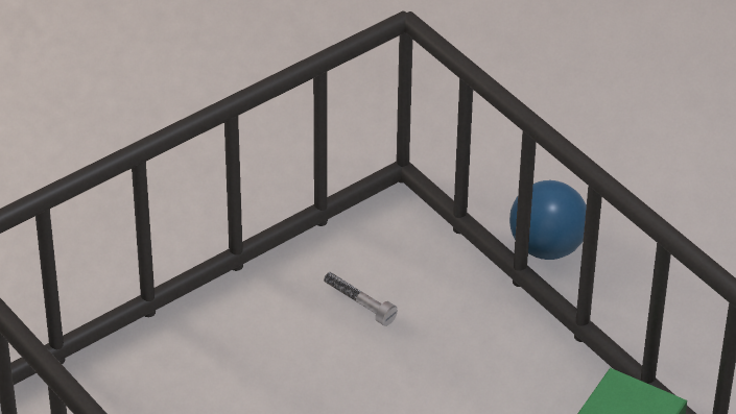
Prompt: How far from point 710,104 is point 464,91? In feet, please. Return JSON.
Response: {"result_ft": 0.6}

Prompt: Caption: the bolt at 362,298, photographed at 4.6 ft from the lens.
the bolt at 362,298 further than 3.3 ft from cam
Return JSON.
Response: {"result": true}

